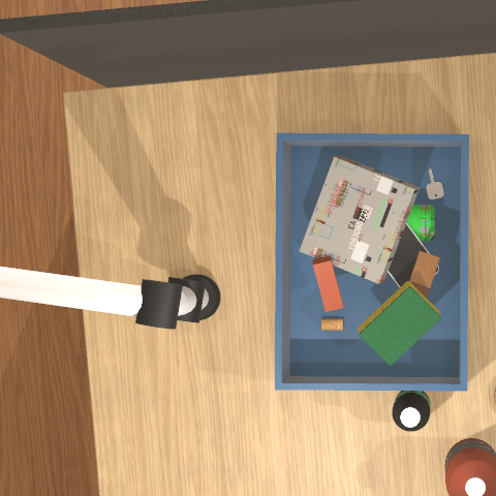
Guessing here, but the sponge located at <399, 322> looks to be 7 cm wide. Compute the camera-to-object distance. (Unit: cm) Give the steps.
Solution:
True size ≈ 8.0 cm
Opposite edges: (381, 304), (416, 341)
Apparent size = √((416 - 381)² + (341 - 304)²) = 51 px
Focal length ≈ 1940 px
Distance = focal length · true size / apparent size = 1940 · 8.0 / 51 = 304.3 cm
